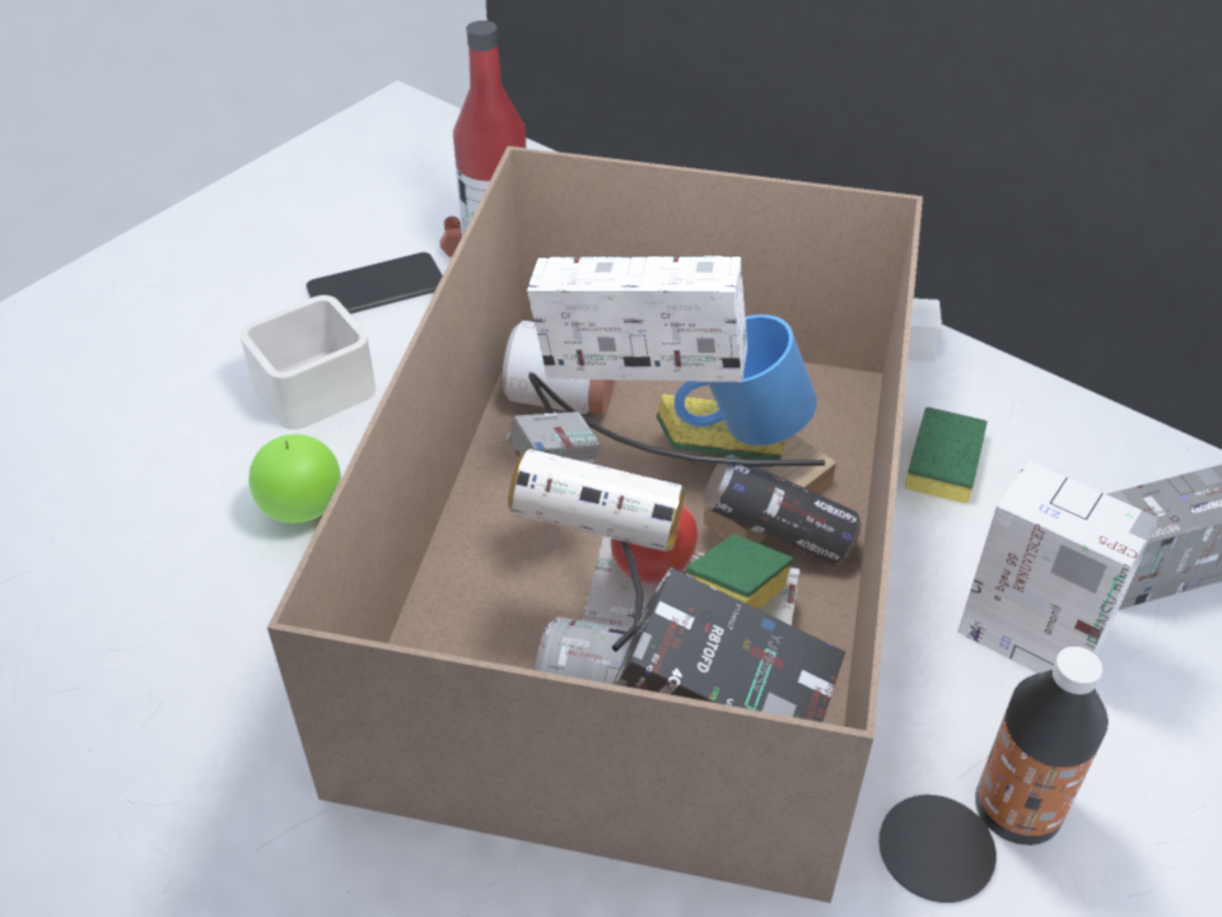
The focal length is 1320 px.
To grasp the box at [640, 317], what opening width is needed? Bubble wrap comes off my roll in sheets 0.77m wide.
about 0.108m
